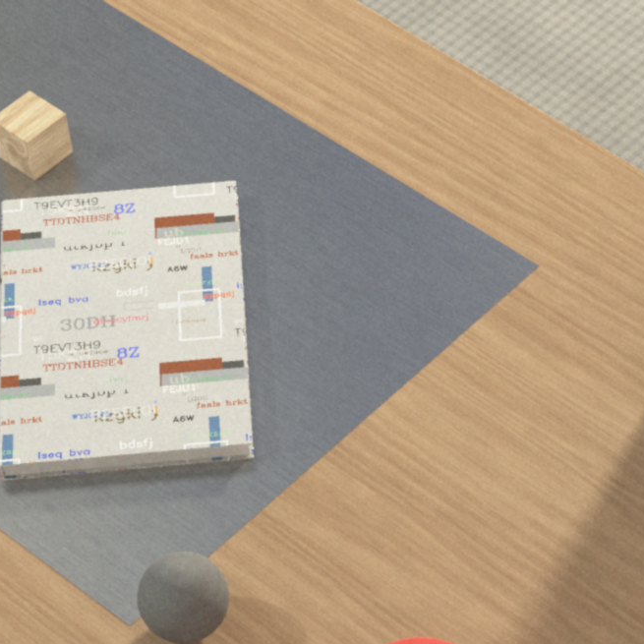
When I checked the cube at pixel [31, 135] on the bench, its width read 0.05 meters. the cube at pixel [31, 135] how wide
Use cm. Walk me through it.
True size = 5.0 cm, as given
There's nothing to calculate: the width is 5.0 cm.
